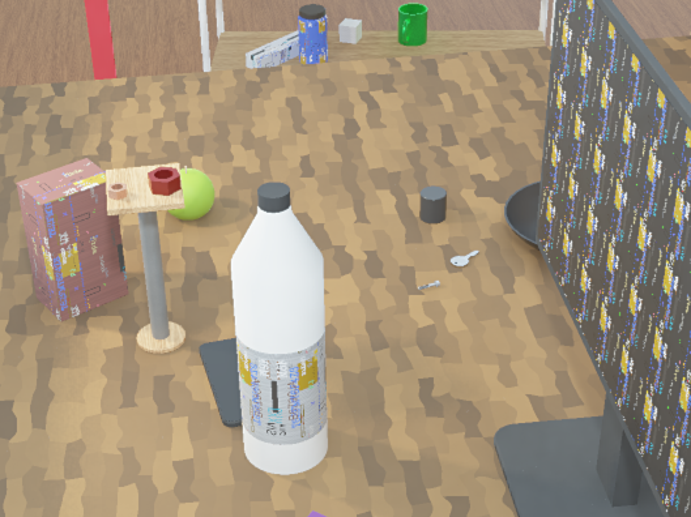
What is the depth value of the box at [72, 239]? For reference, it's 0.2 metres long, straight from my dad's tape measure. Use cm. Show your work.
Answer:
Real span ≈ 20.0 cm (your figure)
Endpoints: (61, 168), (87, 310)
Span in pixels = √((87 − 61)² + (310 − 168)²) = 144 px
Focal length ≈ 1340 px
Depth = focal length × real span ÷ span in pixels = 1340 × 20.0 ÷ 144 = 186.1 cm
